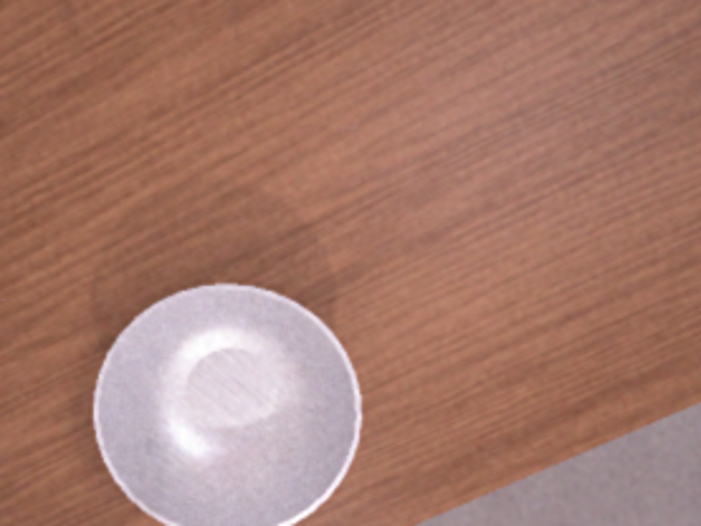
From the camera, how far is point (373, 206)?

34.7 cm.

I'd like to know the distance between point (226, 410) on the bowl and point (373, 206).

17.7 cm.

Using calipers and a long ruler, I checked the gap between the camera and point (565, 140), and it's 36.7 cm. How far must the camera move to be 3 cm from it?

33.7 cm.

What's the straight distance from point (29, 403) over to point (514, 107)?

38.7 cm.

